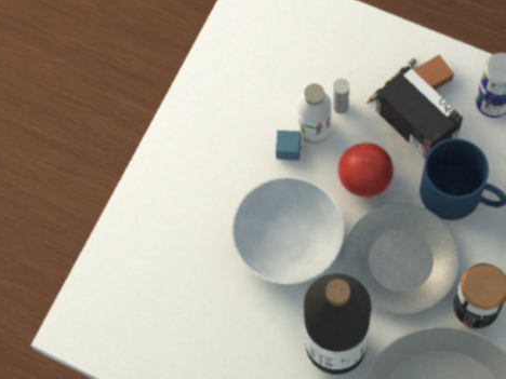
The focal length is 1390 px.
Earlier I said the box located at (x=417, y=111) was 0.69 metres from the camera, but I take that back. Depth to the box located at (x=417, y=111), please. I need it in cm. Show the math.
Physical size ≈ 12.1 cm
Endpoints: (387, 83), (445, 139)
Size in pixels = sqrt((445 - 387)^2 + (139 - 83)^2) = 81 px
Depth = focal length * physical size / size in pixels = 1390 * 12.1 / 81 = 207.6 cm
